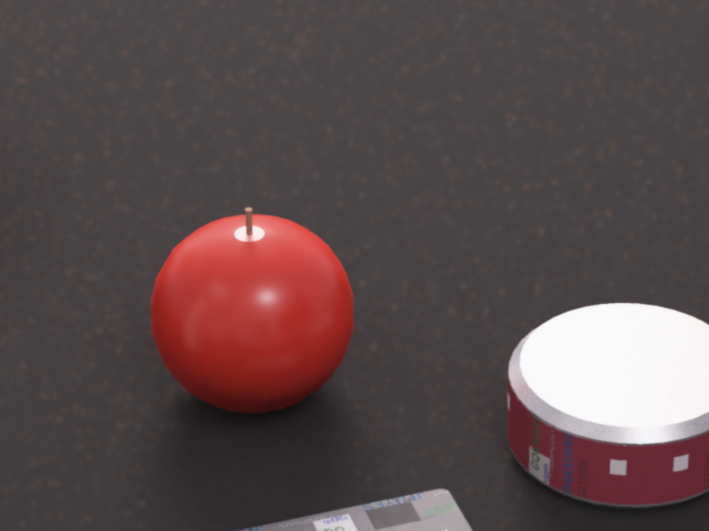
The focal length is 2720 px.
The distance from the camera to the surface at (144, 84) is 120.8 centimetres.
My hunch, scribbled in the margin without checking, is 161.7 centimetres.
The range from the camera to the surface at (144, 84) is 120.8 centimetres.
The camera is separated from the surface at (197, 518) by 94.1 centimetres.
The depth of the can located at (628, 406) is 93.4 centimetres.
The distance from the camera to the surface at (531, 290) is 106.1 centimetres.
